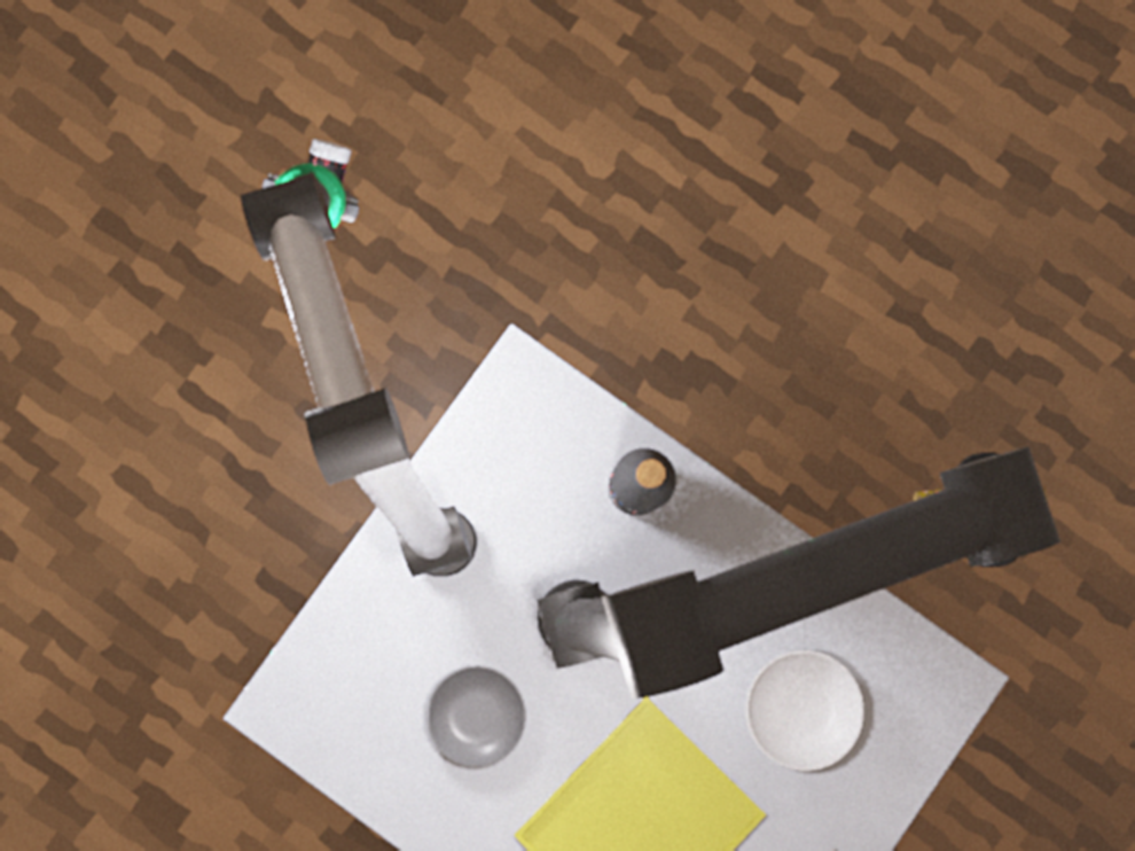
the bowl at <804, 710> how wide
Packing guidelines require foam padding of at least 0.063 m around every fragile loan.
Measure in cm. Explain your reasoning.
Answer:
Distance ≈ 168.9 cm
Endpoints: (747, 710), (862, 710)
Apparent size = 862 - 747 = 115 px
Focal length ≈ 1320 px
Actual size = distance · apparent size / focal length = 168.9 · 115 / 1320 = 14.7 cm
